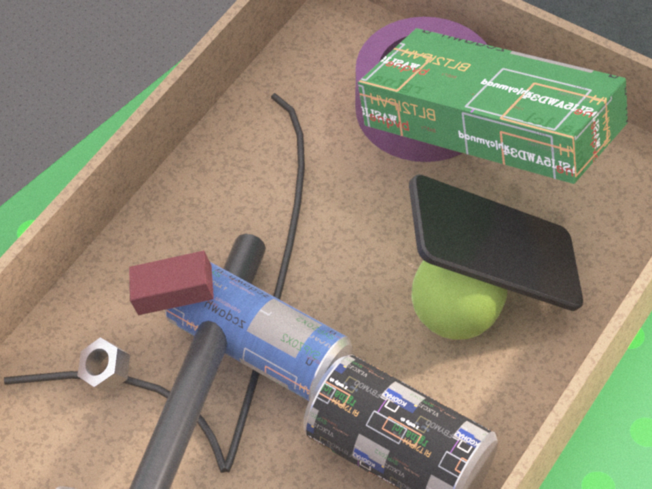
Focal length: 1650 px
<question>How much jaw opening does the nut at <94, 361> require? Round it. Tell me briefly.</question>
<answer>roughly 4 cm</answer>
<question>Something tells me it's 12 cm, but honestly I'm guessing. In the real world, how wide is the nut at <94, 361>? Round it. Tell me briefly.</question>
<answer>About 4 cm.</answer>
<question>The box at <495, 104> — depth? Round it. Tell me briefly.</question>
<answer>The camera is 119 cm from the box at <495, 104>.</answer>
